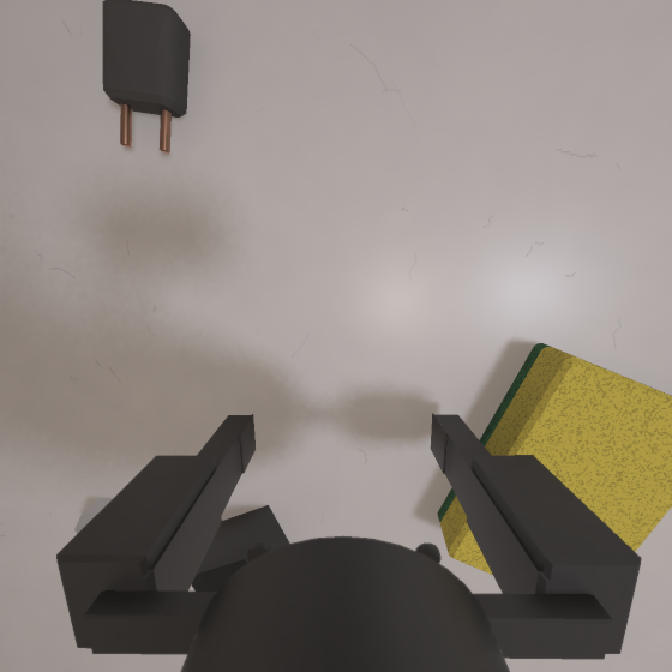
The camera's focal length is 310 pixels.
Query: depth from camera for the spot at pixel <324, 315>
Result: Close to 15.7 cm.
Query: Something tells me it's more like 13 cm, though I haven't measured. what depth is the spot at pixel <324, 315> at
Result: It's about 15.7 cm away.
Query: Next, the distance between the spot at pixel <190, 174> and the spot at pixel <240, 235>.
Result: Approximately 3.7 cm.
